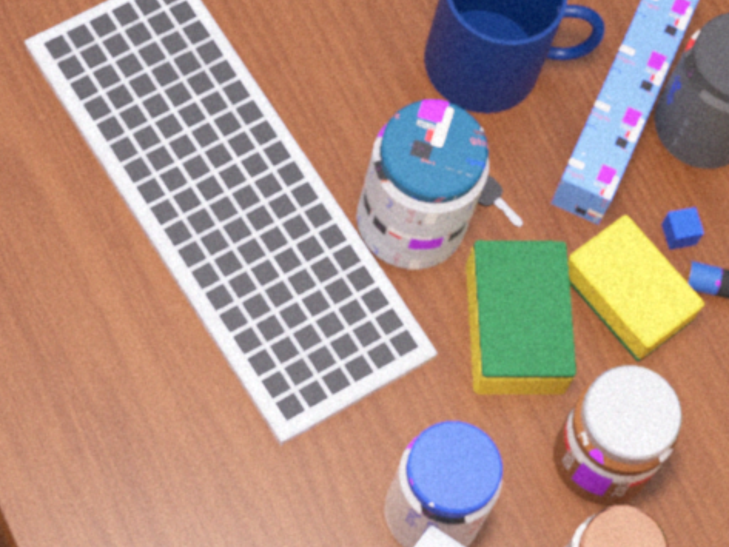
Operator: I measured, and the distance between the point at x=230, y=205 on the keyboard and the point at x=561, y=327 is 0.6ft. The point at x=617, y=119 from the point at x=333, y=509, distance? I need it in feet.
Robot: 0.8ft
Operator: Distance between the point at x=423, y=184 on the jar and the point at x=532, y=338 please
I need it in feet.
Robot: 0.3ft
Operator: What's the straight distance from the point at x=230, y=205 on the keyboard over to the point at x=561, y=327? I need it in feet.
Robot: 0.6ft
